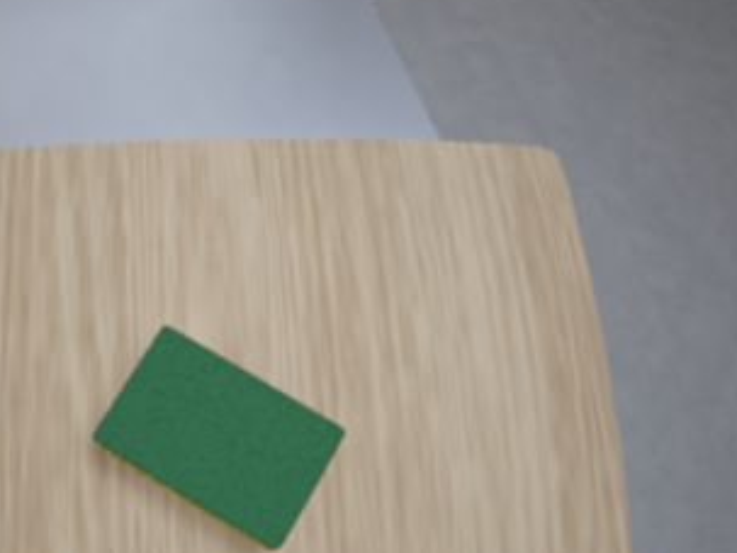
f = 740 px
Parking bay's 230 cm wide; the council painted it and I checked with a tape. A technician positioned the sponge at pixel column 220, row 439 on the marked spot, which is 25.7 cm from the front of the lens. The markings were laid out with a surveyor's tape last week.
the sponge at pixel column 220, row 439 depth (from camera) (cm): 25.7
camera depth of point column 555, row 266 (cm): 34.7
